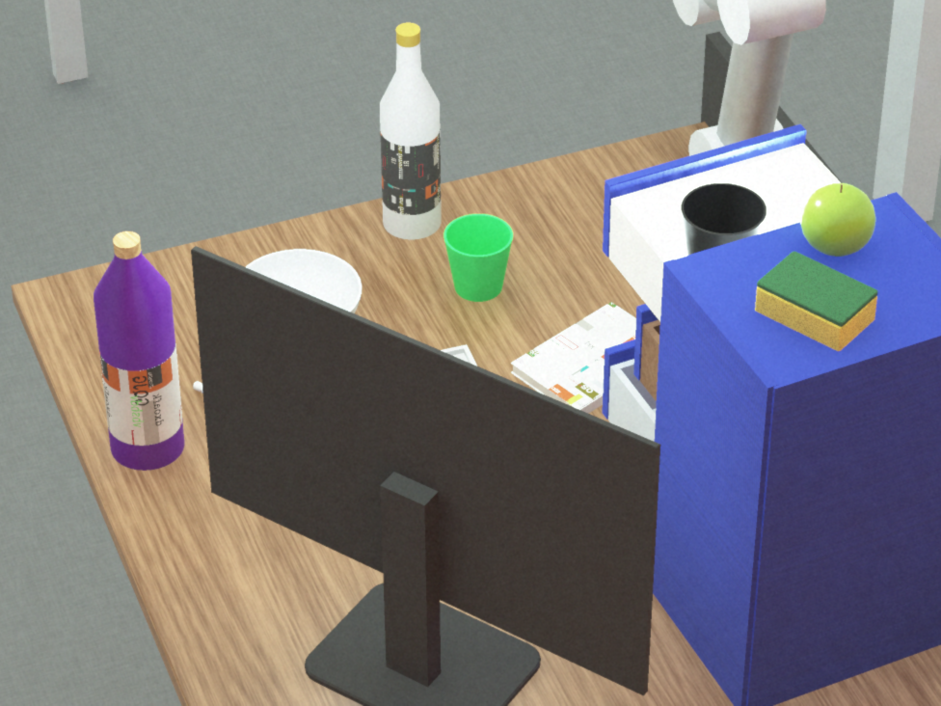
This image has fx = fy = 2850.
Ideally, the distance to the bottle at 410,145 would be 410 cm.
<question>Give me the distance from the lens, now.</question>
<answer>360 cm</answer>
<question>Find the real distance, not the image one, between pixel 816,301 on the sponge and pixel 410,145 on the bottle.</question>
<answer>92 cm</answer>
